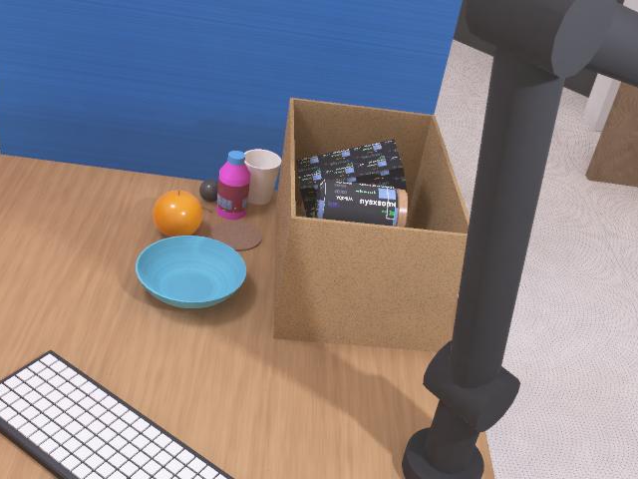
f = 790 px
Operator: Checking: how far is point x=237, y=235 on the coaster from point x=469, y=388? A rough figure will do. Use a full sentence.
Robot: The straight-line distance between point x=237, y=235 on the coaster and point x=469, y=388 is 24 inches.
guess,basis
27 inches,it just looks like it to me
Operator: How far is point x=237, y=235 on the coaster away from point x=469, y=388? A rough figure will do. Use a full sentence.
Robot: Measured point to point, point x=237, y=235 on the coaster and point x=469, y=388 are 24 inches apart.
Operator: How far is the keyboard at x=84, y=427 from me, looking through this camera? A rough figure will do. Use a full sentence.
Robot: The distance from the camera to the keyboard at x=84, y=427 is 39 inches.
